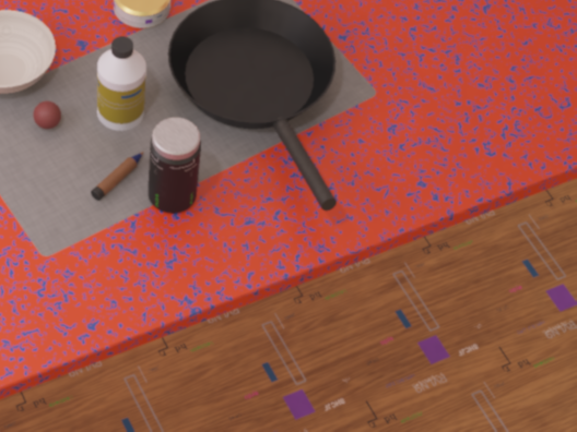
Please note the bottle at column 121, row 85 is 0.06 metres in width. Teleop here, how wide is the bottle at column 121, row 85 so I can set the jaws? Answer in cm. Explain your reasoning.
Real size ≈ 6.0 cm, as given
Answer: 6.0 cm
